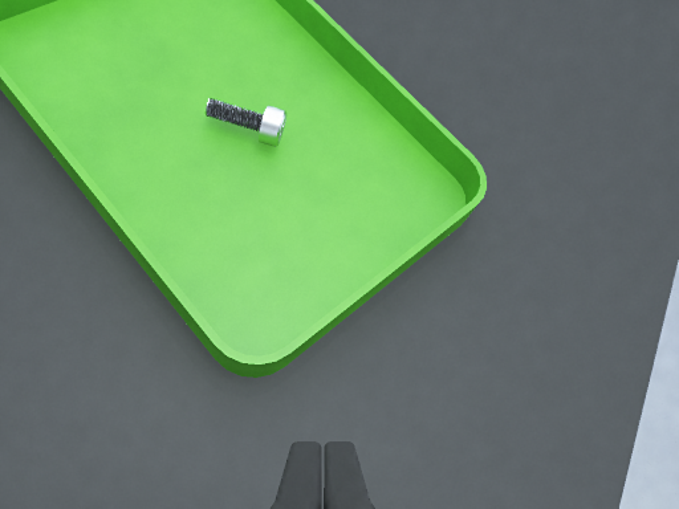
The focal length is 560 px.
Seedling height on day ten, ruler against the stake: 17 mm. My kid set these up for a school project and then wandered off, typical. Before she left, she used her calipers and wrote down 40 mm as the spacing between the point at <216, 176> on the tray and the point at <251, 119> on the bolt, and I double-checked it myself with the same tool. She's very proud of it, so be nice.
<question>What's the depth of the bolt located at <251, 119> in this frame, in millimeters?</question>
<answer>332</answer>
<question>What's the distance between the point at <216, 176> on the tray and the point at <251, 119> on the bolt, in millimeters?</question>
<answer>40</answer>
